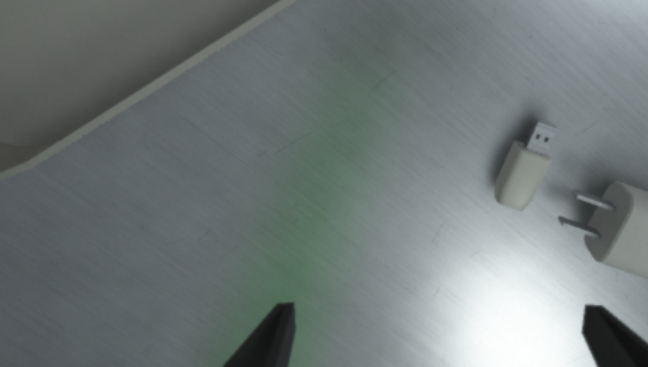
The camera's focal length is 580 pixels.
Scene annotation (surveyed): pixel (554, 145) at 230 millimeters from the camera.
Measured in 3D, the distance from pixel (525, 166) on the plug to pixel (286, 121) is 98 millimeters.
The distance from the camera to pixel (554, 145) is 230 millimeters.
